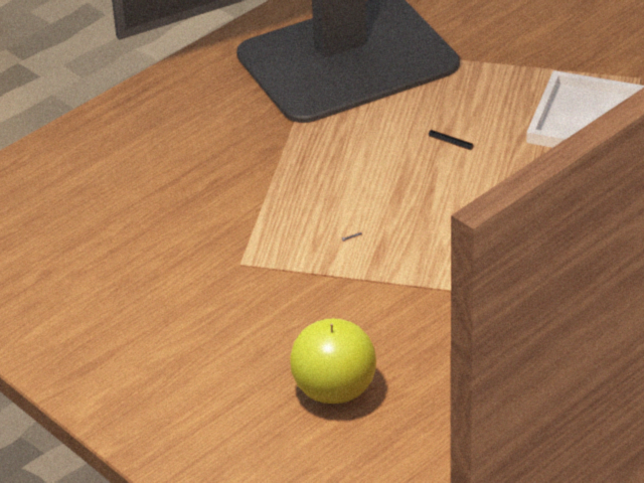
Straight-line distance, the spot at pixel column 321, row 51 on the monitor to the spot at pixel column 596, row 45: 0.32 m.
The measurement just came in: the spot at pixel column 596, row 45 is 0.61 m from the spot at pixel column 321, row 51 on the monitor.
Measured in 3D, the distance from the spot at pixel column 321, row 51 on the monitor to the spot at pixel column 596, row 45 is 0.61 m.
